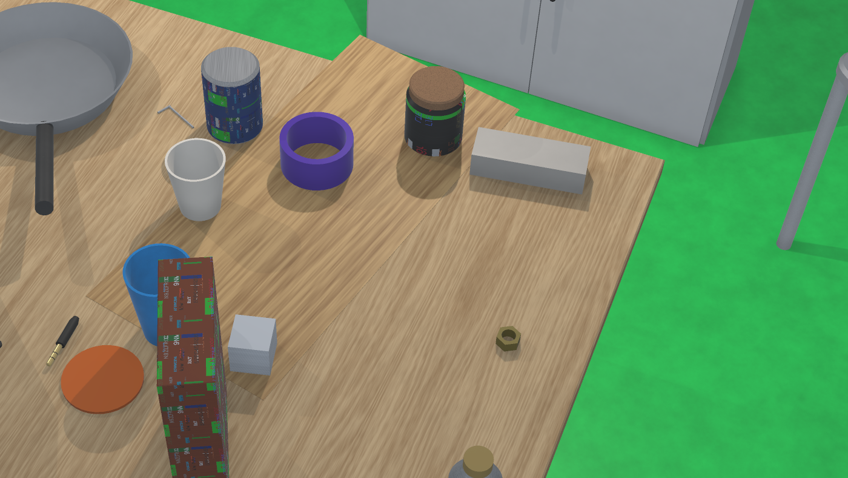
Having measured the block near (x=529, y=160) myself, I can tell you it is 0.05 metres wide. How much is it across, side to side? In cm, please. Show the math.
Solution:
True size ≈ 5.0 cm, as given
So the width is 5.0 cm.
